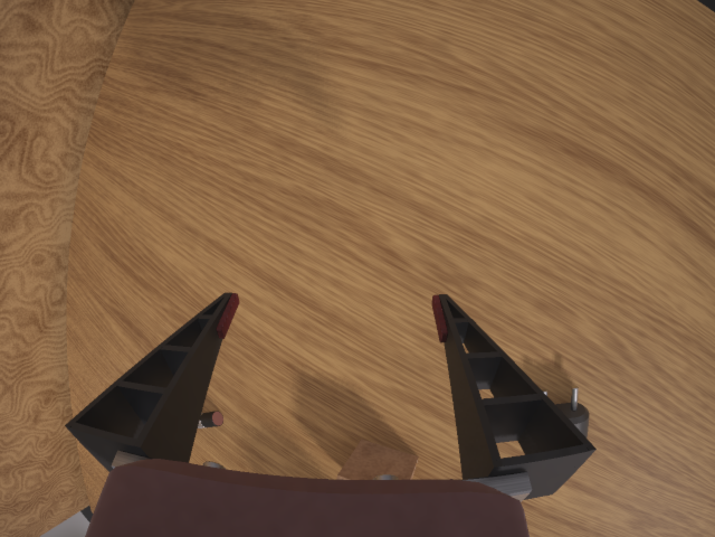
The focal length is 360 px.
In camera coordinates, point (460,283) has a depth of 0.205 m.
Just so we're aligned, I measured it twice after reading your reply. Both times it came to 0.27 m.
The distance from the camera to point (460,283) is 0.27 m.
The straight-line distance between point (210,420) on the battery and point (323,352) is 0.179 m.
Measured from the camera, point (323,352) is 0.323 m away.
